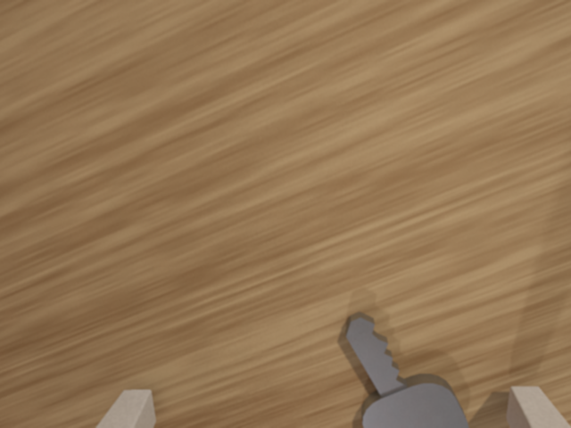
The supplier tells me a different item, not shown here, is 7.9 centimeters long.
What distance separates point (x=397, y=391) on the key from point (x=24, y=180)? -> 9 centimeters
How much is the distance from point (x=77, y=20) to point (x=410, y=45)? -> 5.8 centimeters
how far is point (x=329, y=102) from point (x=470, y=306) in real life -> 5.4 centimeters
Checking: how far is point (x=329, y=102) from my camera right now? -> 9.7 centimeters
